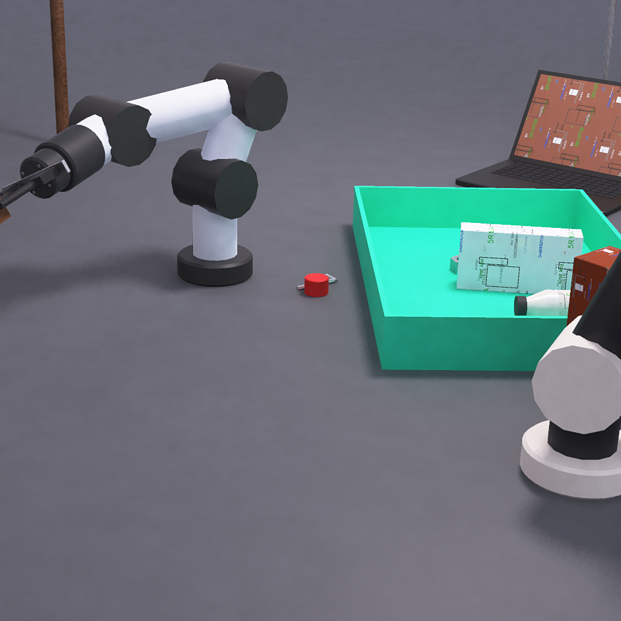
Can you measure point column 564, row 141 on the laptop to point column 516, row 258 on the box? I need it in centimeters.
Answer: Around 75 centimeters, point to point.
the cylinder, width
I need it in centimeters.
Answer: It measures about 4 centimeters.
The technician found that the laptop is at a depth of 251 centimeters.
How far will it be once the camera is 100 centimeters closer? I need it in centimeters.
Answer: That comes to 151 centimeters.
